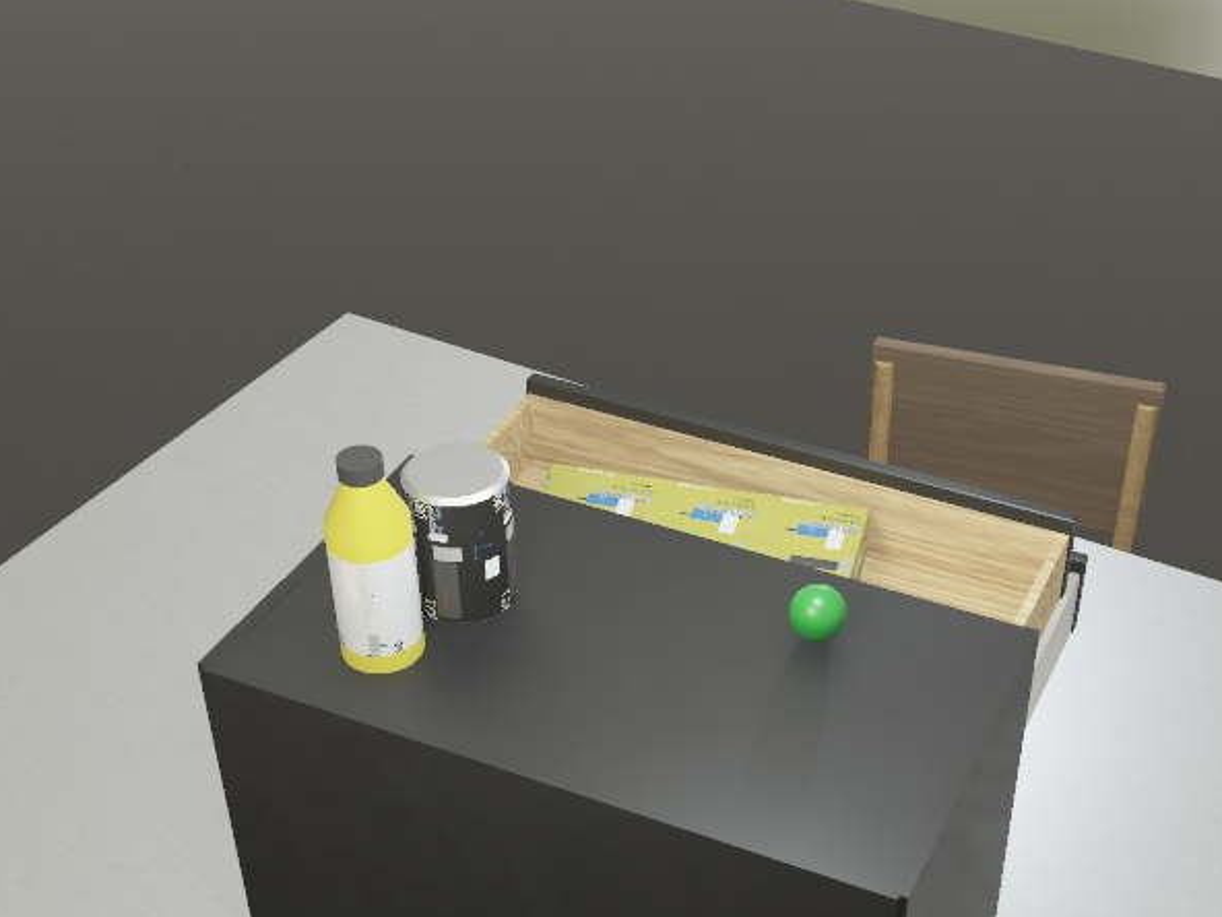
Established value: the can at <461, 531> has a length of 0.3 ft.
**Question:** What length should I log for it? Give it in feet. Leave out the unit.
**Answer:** 0.3

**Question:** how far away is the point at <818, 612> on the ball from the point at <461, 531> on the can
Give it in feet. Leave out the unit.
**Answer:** 0.6

